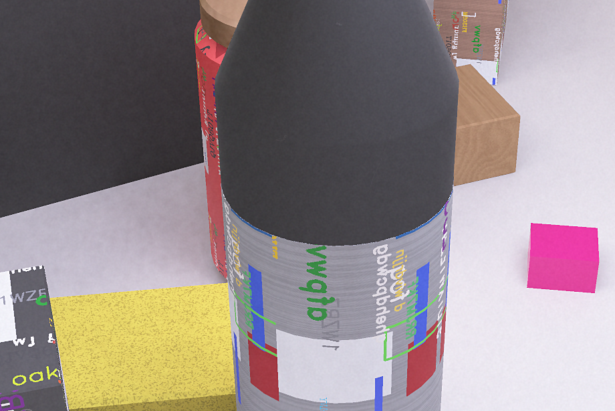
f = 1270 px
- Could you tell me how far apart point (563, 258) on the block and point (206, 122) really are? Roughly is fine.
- 18 centimeters
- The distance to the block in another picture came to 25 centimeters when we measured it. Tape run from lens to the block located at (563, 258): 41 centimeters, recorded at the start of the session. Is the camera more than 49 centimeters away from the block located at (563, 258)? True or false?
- false
